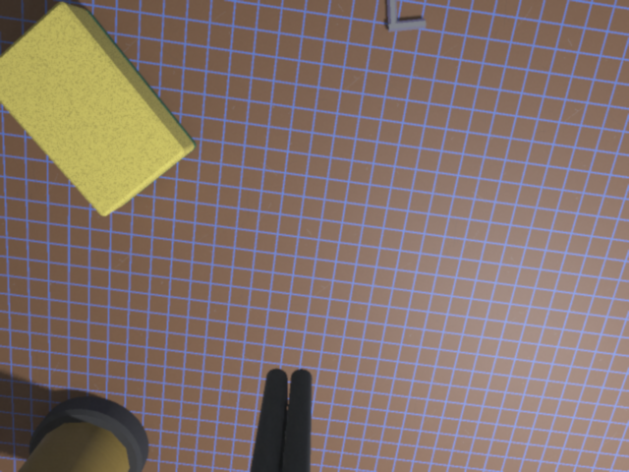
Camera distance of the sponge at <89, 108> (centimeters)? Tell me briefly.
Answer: About 30.9 centimeters from the camera.
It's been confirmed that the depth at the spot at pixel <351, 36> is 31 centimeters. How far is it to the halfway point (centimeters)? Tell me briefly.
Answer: It works out to 15.5 centimeters.
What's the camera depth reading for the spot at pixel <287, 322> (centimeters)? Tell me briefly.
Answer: It's 36.4 centimeters away.
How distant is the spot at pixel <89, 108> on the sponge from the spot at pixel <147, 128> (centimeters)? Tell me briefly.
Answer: I get 3.4 centimeters.
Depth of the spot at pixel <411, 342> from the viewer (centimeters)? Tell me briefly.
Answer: The camera is 36.9 centimeters from the spot at pixel <411, 342>.
